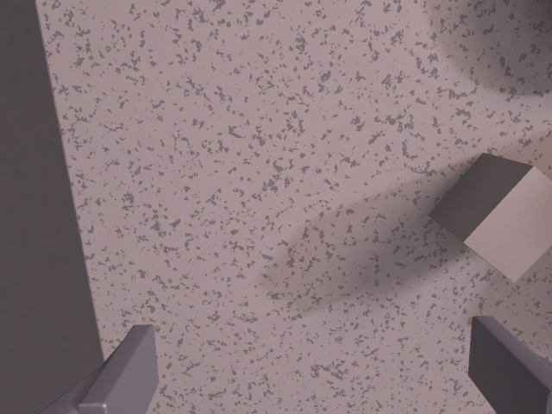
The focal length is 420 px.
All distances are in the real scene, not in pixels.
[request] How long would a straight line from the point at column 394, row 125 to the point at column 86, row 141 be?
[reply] 188 mm
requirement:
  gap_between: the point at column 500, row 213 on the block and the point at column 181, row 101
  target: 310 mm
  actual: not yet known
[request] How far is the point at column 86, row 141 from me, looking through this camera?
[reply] 257 mm
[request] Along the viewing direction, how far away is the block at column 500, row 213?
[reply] 216 mm
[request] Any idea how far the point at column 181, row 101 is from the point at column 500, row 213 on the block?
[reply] 187 mm
